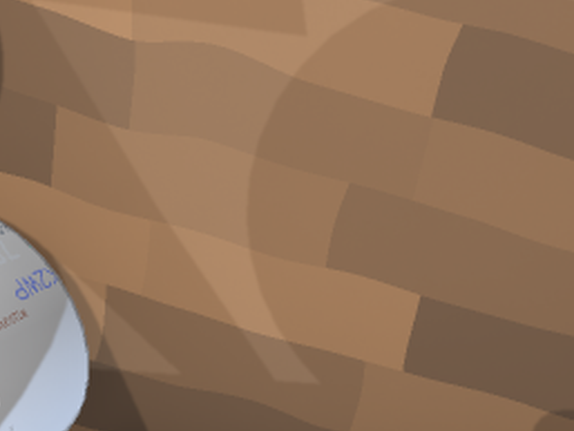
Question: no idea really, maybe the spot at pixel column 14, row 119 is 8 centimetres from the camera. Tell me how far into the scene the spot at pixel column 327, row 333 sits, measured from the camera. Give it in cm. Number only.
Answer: 14

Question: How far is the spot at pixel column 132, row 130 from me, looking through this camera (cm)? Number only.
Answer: 14

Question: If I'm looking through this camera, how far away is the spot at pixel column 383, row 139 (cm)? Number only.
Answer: 13

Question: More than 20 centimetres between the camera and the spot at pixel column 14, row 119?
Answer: No.

